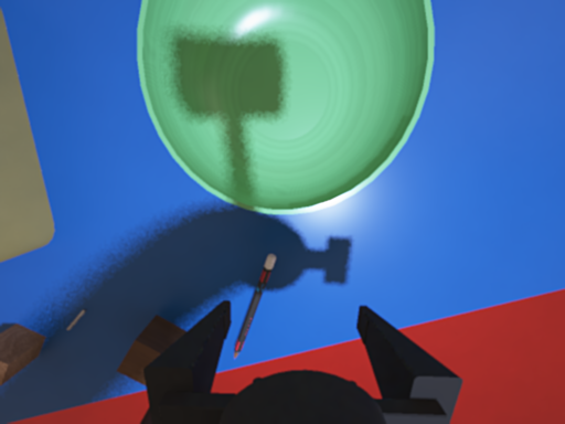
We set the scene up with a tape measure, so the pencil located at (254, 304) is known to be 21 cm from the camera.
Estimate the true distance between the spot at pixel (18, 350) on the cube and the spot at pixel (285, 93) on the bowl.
~36.6 cm

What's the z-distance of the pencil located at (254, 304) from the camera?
21 cm

